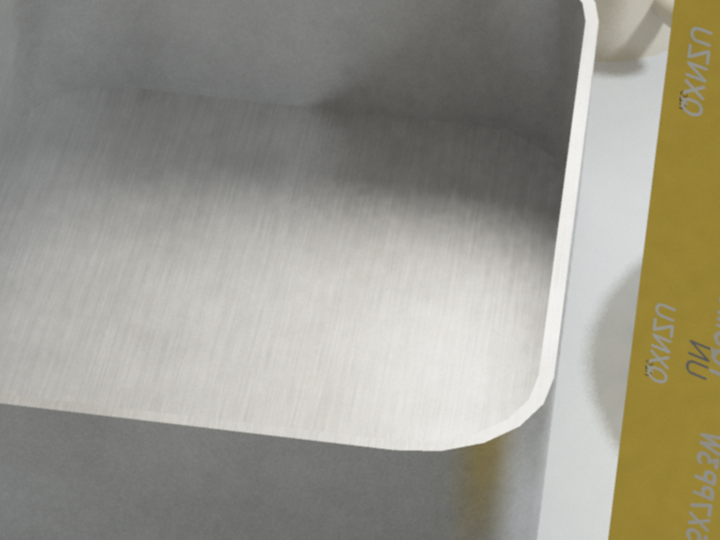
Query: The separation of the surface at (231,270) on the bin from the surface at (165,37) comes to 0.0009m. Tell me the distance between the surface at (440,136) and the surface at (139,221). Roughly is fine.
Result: 0.11m
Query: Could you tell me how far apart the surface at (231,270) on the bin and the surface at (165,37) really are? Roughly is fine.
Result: 0.0009m can't be right. It looks like about 0.11m.
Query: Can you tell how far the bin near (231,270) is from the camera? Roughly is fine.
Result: 1.01m
